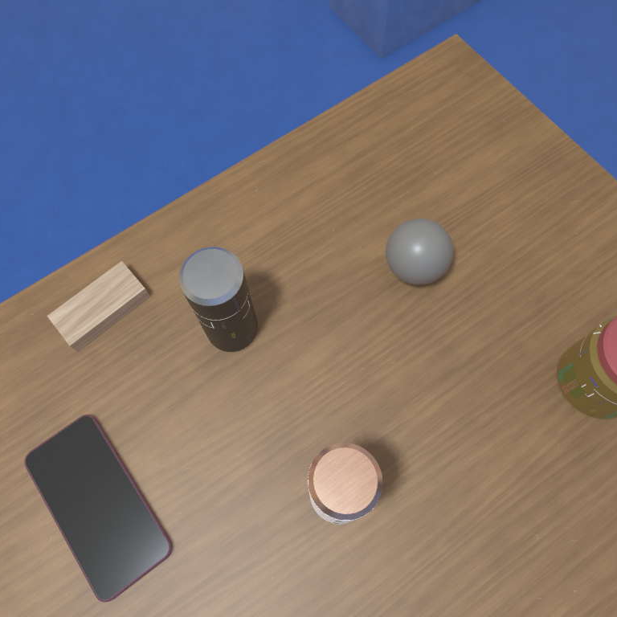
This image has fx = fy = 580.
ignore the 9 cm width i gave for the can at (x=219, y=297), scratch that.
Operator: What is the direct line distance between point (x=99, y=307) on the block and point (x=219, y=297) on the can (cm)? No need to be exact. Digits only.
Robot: 18
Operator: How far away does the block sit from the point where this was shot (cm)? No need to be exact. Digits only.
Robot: 58
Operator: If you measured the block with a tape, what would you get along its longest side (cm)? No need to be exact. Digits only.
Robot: 9
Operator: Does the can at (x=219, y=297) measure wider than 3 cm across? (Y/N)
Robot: Y
